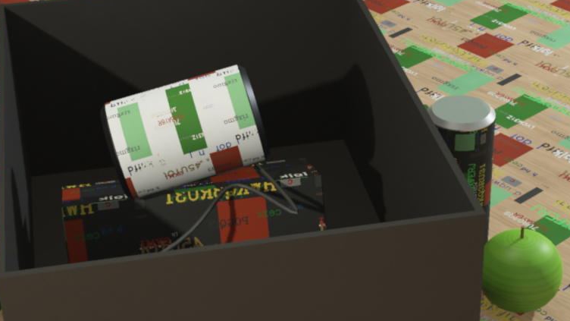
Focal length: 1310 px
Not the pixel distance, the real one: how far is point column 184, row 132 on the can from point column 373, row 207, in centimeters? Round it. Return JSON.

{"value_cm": 25}

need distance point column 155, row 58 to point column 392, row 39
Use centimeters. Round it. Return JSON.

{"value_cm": 35}

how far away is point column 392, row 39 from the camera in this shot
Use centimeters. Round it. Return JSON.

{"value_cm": 142}

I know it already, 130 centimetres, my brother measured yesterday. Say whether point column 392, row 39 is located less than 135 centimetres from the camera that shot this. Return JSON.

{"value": true}

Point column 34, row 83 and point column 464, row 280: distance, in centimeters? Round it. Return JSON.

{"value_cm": 44}

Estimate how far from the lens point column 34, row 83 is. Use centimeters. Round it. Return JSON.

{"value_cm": 105}

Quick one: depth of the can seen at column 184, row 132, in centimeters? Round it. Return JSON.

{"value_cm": 85}

